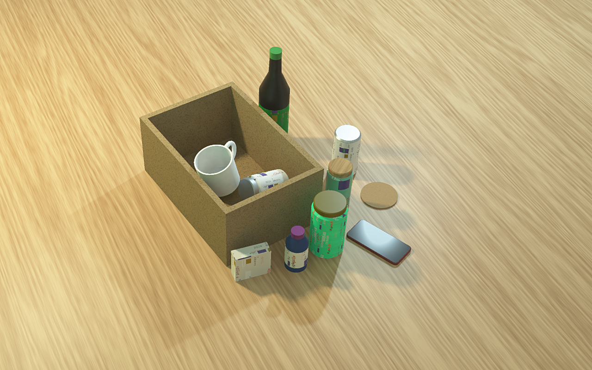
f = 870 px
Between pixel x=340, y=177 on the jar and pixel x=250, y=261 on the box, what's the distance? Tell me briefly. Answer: My estimate is 0.29 m.
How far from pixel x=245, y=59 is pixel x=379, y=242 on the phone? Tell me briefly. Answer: The distance is about 0.79 m.
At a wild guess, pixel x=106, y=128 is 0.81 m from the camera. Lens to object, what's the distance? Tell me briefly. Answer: I'd estimate 2.28 m.
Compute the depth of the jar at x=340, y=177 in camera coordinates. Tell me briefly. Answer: Roughly 2 m from the viewpoint.
